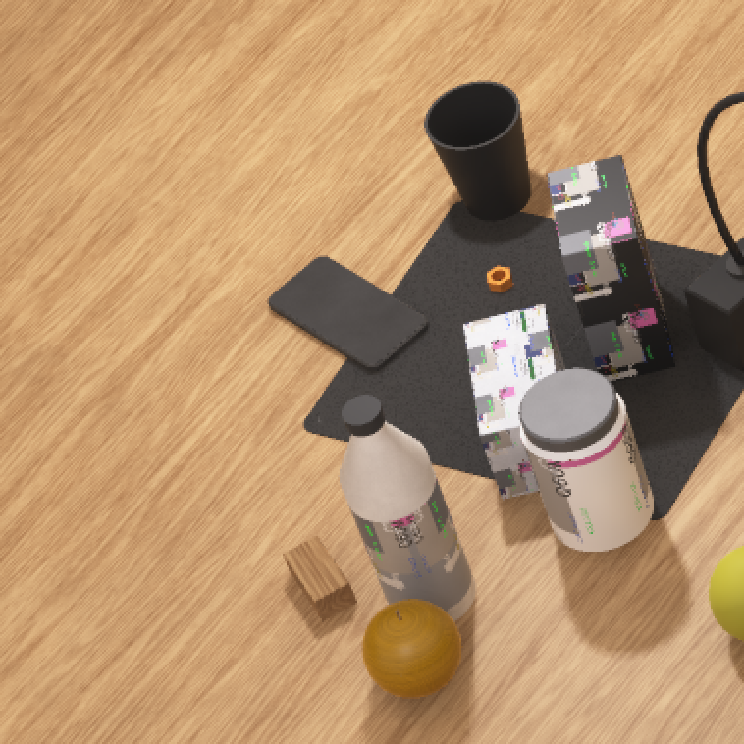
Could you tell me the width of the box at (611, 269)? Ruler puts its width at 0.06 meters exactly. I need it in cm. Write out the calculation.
Actual size ≈ 6.0 cm (from the question)
No estimate is needed, so the answer is 6.0 cm.
